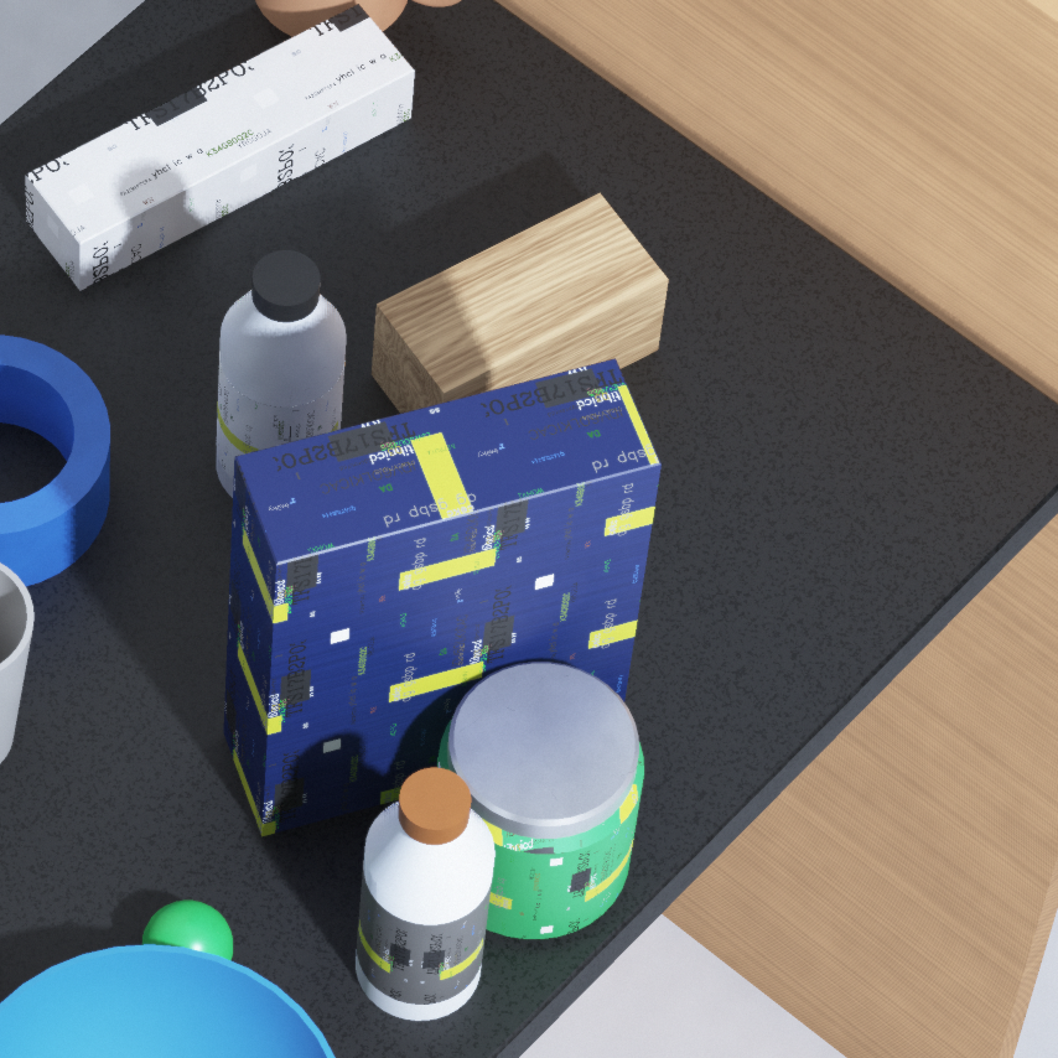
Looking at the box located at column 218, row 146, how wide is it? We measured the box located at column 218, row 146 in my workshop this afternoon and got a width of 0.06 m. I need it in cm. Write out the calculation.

Real size = 6.0 cm (from the question)
So the width is 6.0 cm.
